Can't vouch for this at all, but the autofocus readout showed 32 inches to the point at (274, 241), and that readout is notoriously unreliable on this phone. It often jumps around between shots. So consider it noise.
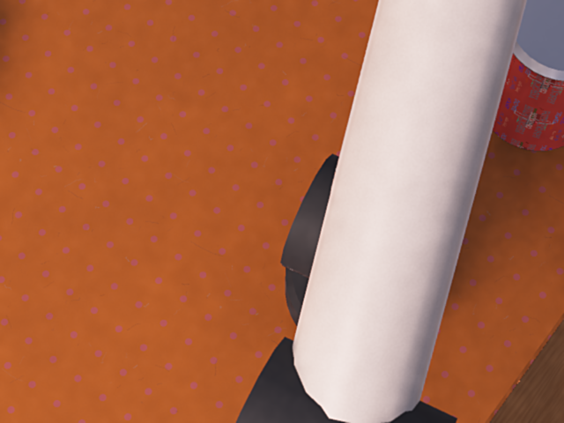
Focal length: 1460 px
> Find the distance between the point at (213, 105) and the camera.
Looks like 36.9 inches.
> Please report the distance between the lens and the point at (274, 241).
Maybe 35.6 inches.
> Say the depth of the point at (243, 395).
I'd estimate 34.3 inches.
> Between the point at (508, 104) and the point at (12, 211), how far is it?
That's roughly 12.3 inches.
